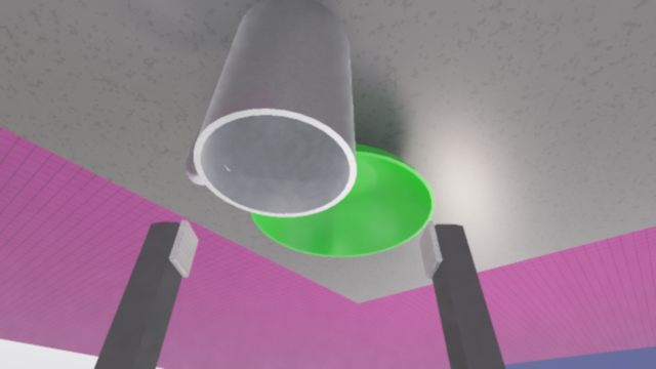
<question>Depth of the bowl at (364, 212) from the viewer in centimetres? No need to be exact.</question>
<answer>Depth: 36cm.</answer>
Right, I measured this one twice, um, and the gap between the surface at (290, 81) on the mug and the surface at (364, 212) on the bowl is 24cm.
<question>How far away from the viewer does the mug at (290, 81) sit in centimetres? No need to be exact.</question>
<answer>That's 15cm.</answer>
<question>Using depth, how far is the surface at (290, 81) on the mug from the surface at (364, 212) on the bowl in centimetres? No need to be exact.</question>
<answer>It comes to 24cm.</answer>
